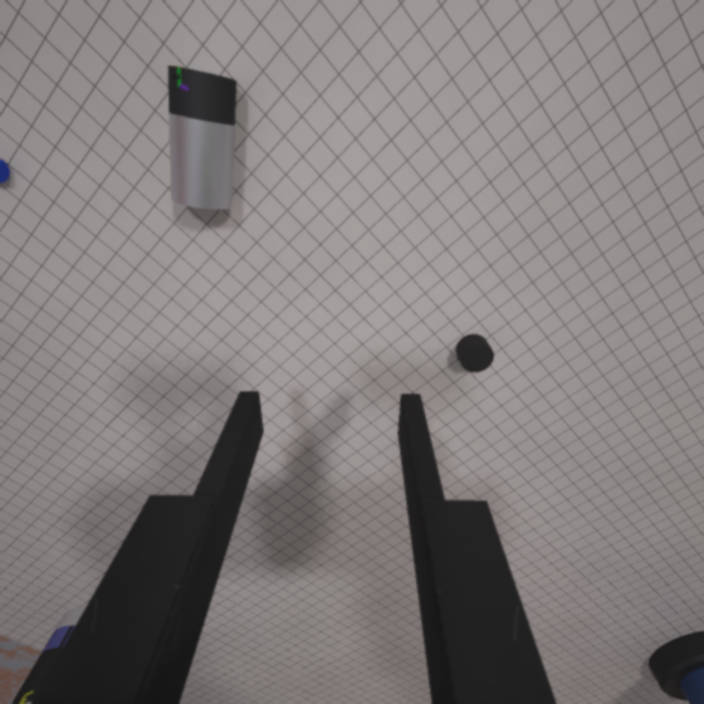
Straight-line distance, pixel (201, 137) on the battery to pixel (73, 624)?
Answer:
My estimate is 40.3 cm.
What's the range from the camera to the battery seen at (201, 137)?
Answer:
Around 16.4 cm.
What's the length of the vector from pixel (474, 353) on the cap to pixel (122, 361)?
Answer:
Approximately 20.2 cm.
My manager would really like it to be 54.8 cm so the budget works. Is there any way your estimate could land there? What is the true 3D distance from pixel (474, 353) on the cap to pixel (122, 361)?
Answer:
It comes to 20.2 cm.
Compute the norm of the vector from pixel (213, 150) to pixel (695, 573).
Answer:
That's roughly 46.1 cm.
